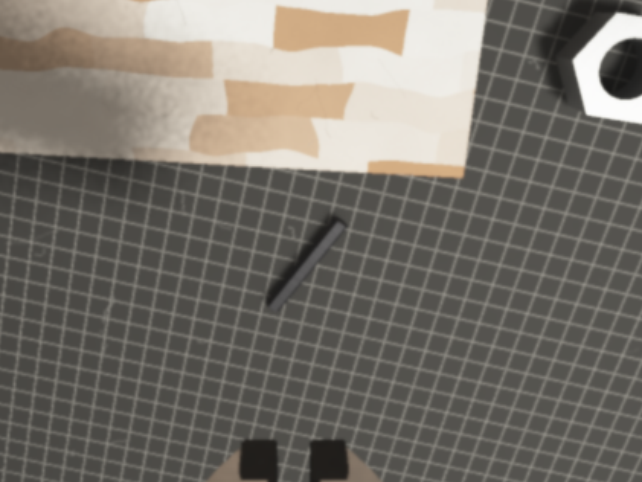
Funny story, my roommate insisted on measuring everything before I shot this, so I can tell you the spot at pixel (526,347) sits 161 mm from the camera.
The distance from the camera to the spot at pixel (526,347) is 161 mm.
